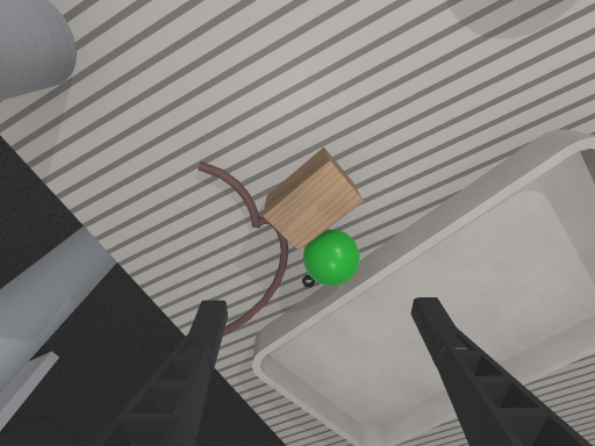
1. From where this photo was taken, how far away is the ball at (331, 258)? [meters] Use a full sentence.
The distance between the lens and the ball at (331, 258) is 0.215 meters.
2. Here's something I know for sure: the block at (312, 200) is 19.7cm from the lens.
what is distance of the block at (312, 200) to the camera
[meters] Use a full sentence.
The camera sees the block at (312, 200) at a depth of 0.197 meters.
